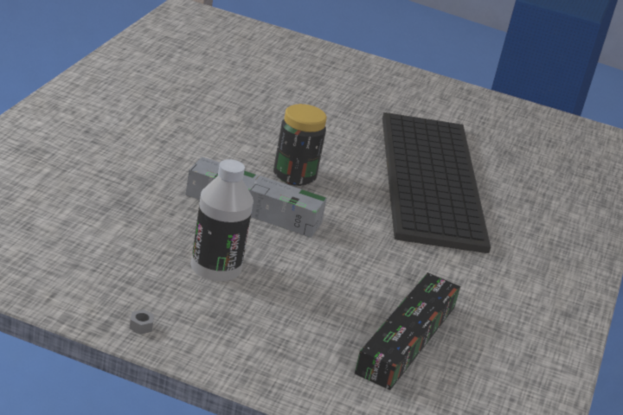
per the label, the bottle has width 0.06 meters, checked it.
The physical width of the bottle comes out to 0.06 meters.
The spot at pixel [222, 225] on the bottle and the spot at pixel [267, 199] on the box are 0.16 meters apart.
